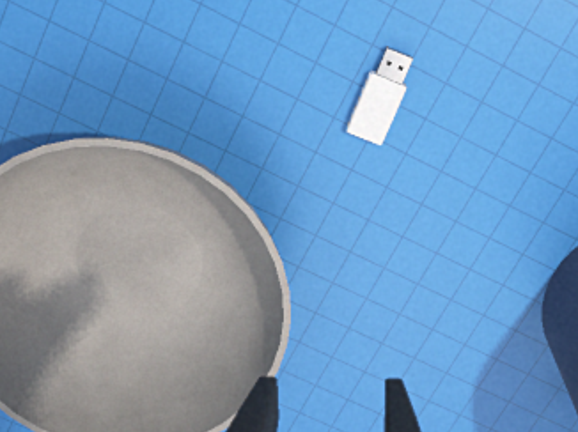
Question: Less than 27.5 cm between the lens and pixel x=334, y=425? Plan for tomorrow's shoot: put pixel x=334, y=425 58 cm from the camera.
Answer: no

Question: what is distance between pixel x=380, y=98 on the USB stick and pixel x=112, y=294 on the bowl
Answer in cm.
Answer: 15.5 cm

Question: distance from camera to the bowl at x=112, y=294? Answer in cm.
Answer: 41 cm

